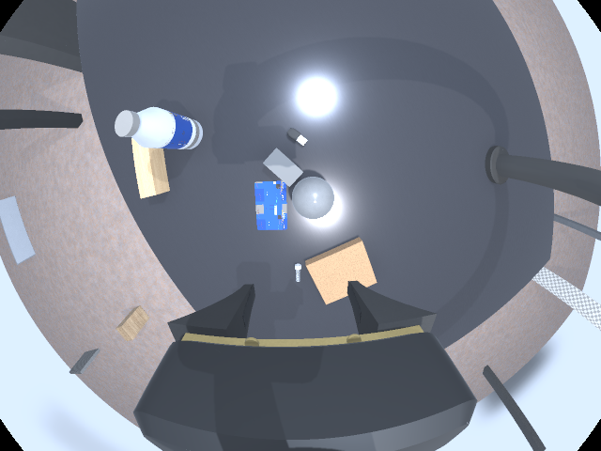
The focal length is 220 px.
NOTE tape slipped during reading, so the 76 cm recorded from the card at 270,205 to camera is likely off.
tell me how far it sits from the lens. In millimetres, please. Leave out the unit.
380
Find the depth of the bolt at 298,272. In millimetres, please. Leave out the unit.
409
